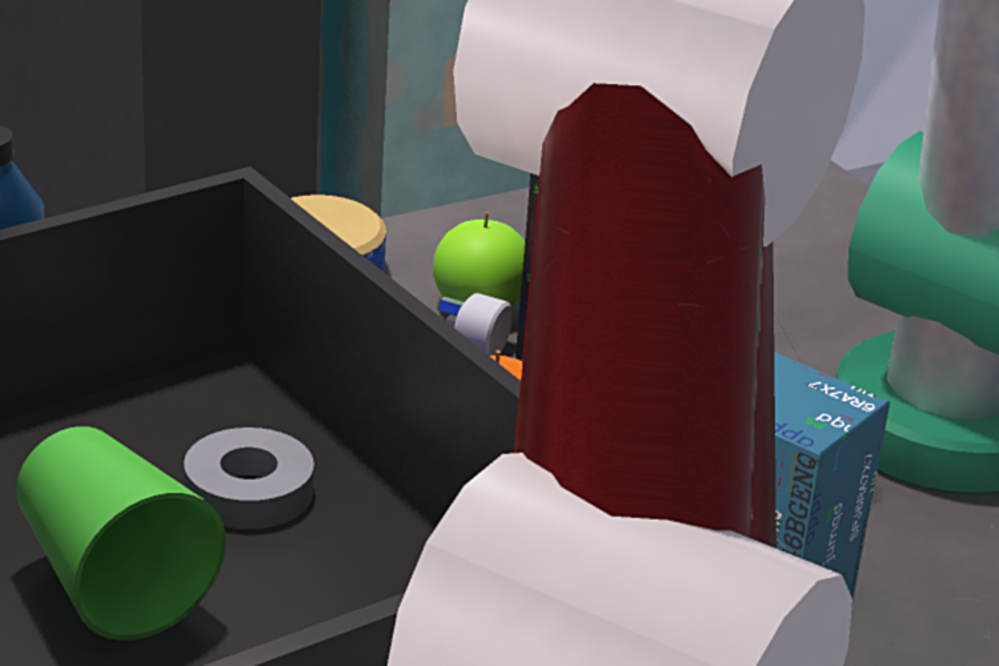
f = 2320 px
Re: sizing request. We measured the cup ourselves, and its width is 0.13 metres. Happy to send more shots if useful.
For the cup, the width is 0.13 metres.
